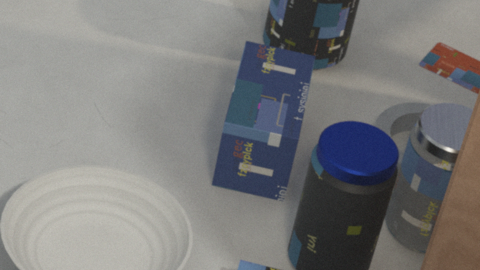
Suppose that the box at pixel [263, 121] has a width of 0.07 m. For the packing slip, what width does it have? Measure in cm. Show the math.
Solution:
True size ≈ 7.0 cm (your figure)
No estimate is needed, so the answer is 7.0 cm.
